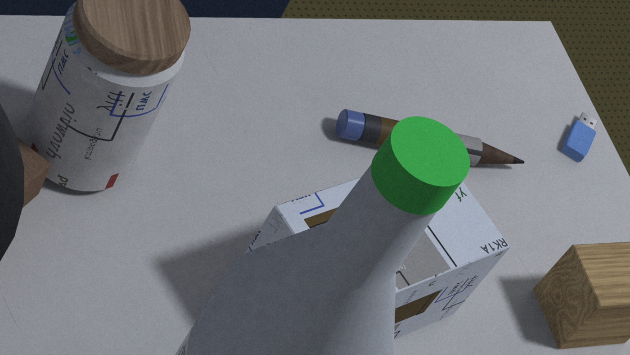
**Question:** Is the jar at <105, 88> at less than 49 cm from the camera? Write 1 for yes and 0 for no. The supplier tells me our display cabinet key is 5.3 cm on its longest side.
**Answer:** 0

